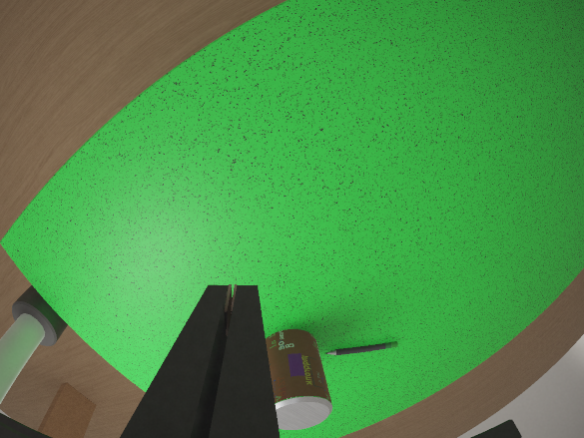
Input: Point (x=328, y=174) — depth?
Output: 27.4 cm
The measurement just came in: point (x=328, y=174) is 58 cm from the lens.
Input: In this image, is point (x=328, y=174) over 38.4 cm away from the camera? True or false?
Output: true
